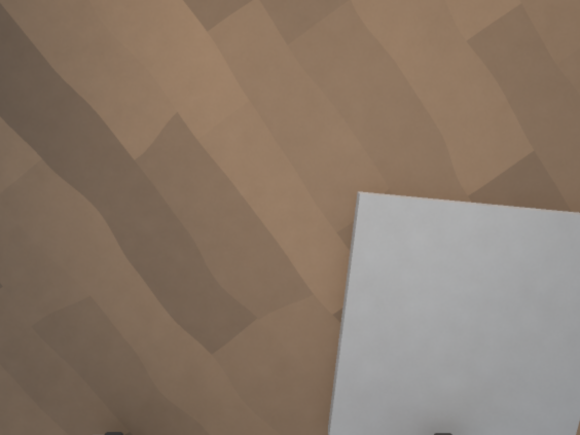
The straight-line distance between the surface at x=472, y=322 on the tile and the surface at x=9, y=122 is 6.5 inches.
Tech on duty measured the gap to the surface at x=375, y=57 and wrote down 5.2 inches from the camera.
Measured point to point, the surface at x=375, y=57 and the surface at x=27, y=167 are 4.7 inches apart.
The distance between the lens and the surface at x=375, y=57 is 5.2 inches.
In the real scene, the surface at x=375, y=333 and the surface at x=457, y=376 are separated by 1.4 inches, point to point.
